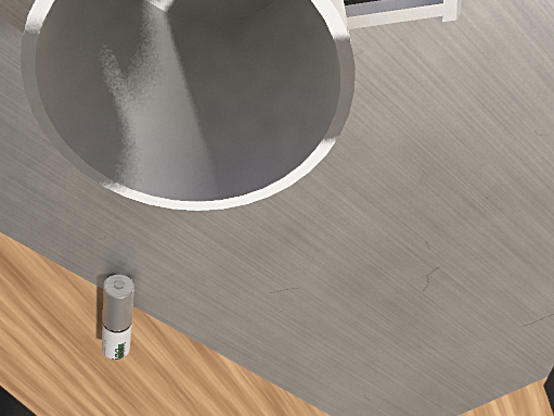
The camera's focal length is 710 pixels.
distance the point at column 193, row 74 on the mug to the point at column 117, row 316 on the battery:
15.5 cm.
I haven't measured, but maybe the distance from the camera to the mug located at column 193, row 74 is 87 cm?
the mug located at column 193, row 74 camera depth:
21.3 cm.
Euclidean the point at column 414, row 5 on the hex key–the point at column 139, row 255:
16.4 cm.
